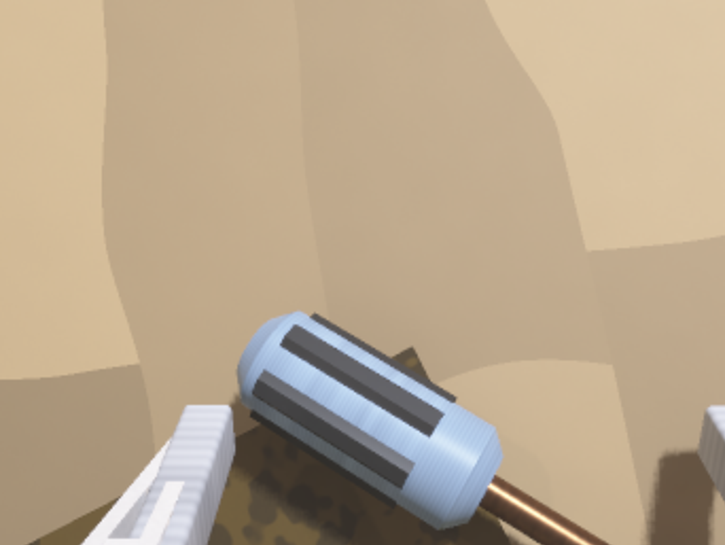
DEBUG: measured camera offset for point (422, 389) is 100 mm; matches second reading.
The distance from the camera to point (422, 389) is 100 mm.
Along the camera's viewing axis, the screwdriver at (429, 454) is 94 mm out.
